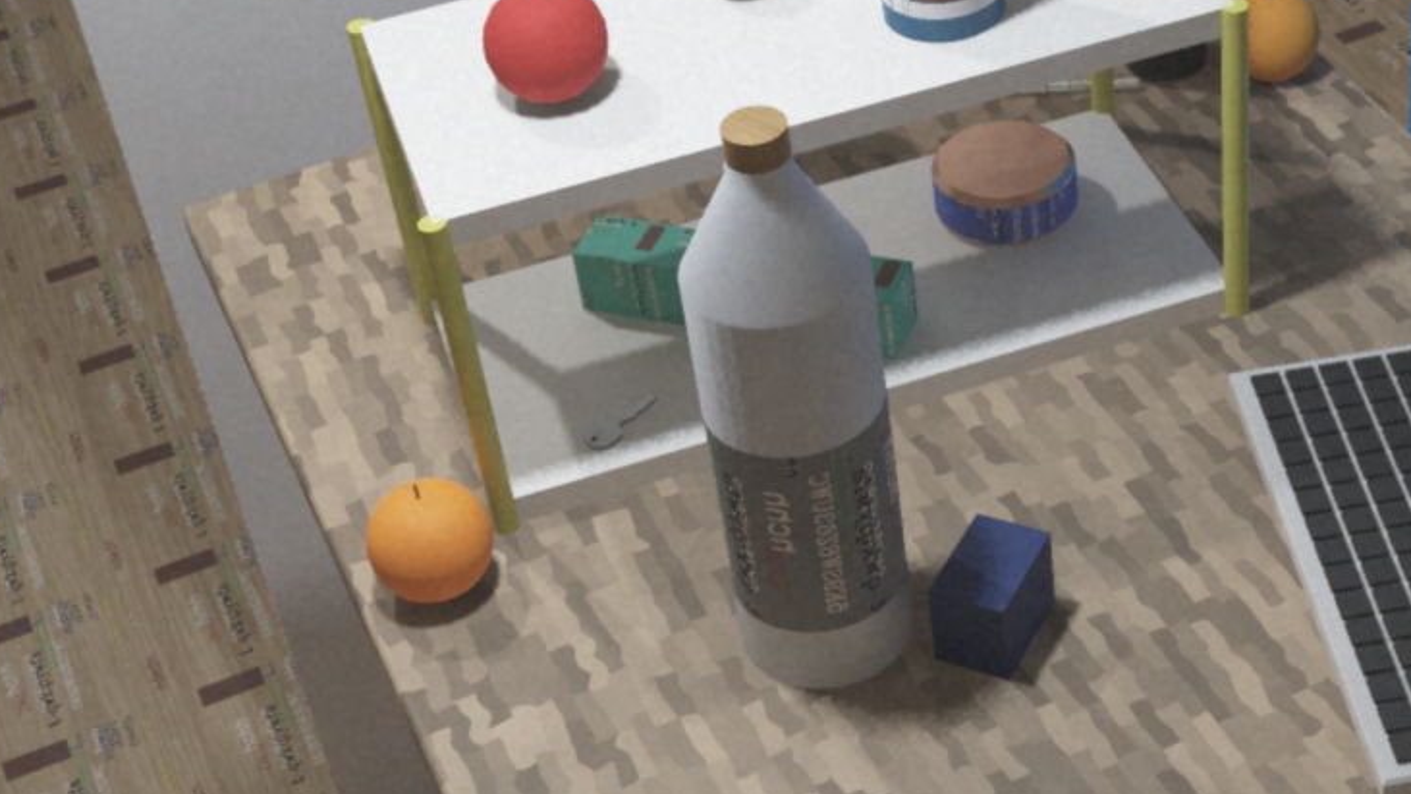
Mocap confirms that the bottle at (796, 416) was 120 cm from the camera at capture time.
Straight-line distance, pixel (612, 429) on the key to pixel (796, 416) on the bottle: 27 cm.
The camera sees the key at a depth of 144 cm.
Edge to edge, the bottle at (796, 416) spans 8 cm.
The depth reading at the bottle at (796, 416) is 120 cm.
